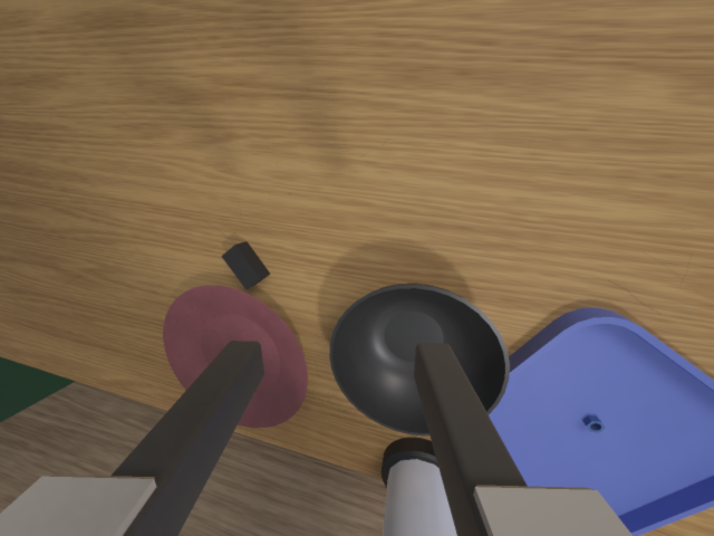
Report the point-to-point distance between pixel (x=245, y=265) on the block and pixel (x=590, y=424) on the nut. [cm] 36.8
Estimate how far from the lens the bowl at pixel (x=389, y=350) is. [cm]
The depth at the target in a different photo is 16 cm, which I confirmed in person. 26.7
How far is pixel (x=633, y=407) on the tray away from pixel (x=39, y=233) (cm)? 72.1
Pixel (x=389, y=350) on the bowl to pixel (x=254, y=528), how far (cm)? 53.1
